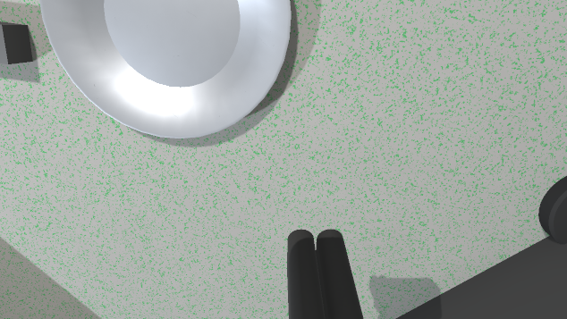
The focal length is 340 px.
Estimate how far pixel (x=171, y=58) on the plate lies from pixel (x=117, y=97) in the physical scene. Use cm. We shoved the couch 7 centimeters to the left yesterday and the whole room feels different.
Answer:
6.7
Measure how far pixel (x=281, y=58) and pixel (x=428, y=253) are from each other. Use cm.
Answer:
28.4
